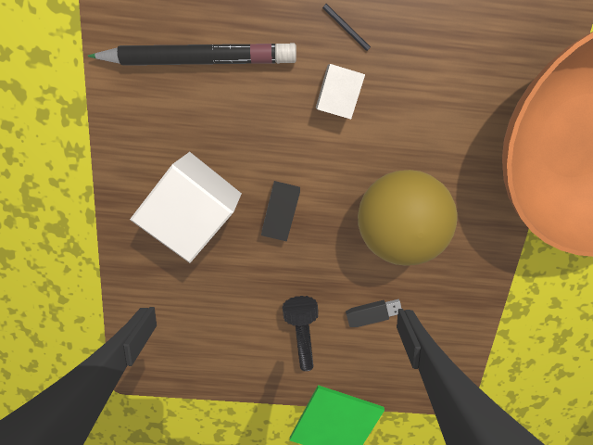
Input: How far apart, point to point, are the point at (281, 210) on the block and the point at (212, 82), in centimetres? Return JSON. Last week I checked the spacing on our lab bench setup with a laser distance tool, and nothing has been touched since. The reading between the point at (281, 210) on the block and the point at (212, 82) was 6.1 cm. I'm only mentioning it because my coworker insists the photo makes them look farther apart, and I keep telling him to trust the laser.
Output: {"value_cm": 6.1}
